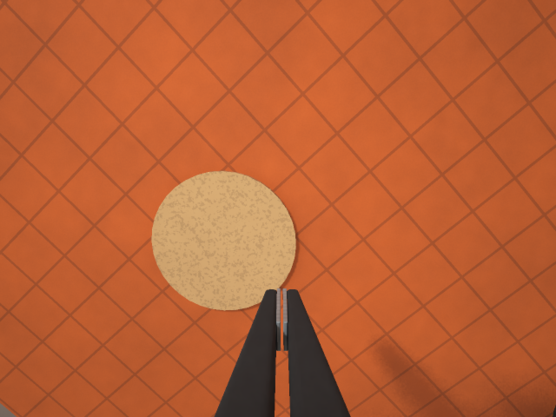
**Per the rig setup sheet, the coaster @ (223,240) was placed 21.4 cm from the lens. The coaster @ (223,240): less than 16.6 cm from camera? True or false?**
False.

